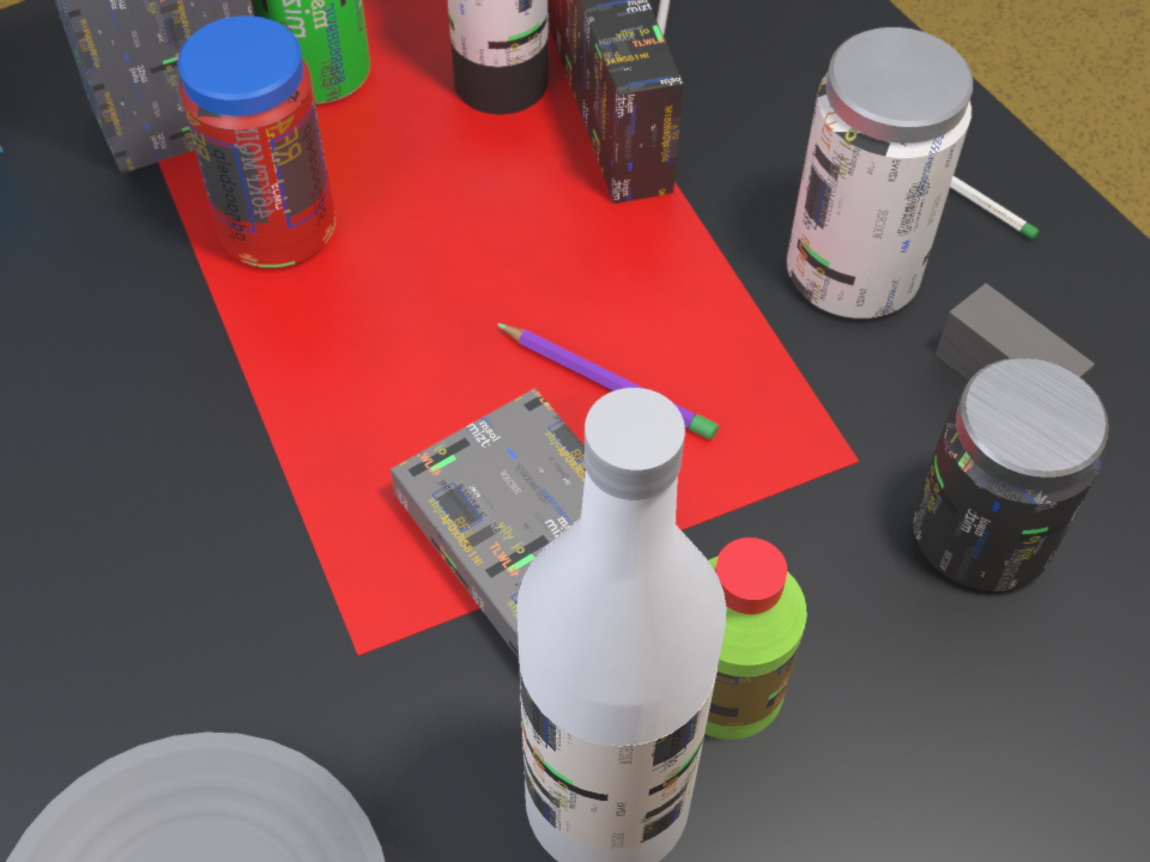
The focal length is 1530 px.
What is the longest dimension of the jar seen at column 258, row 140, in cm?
About 14.1 cm
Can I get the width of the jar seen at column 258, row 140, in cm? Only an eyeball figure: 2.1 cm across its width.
About 6.7 cm
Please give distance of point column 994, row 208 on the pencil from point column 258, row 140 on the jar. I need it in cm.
About 43 cm
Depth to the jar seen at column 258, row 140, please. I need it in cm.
About 79.6 cm
